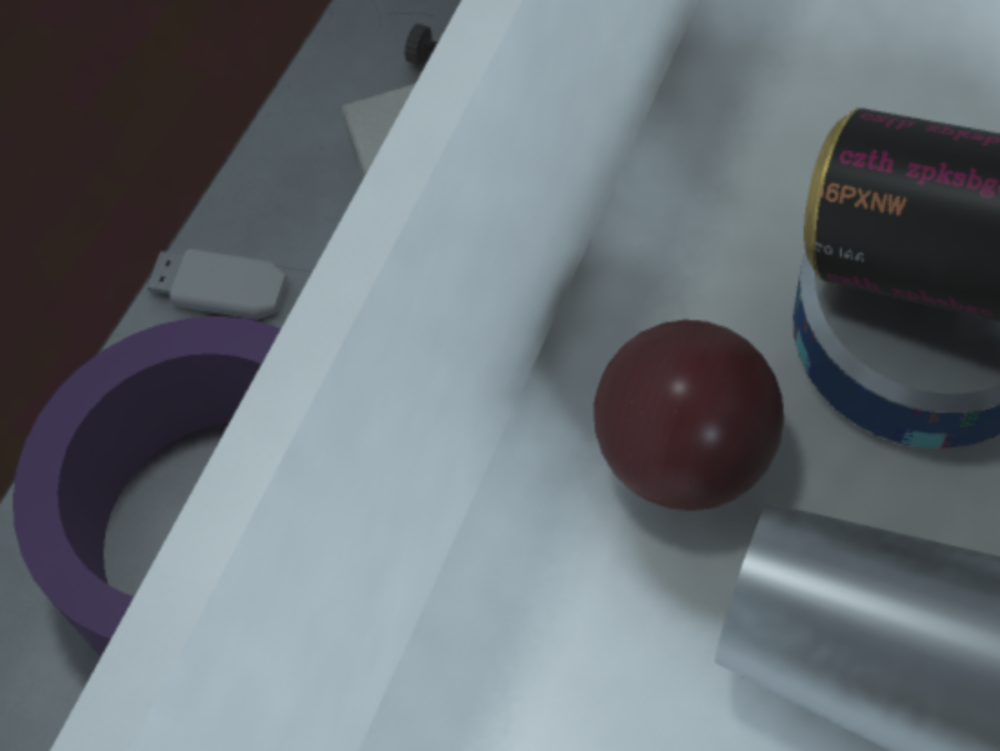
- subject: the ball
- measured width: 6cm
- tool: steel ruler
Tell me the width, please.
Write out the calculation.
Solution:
True span = 6.0 cm, as given
So the width is 6.0 cm.
